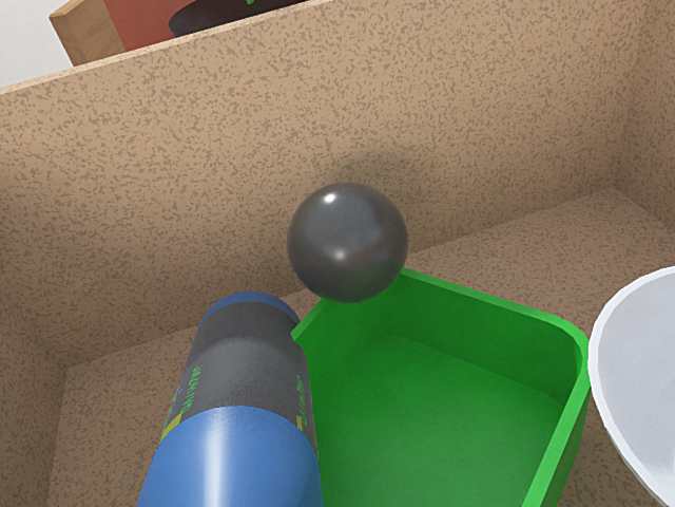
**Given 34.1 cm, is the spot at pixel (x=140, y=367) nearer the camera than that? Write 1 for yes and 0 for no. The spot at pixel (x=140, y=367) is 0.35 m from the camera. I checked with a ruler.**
0.

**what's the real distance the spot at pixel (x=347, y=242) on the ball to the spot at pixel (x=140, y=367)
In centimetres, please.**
About 19 cm.

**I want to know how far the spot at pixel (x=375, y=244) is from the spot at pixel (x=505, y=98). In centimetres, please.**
About 15.1 cm.

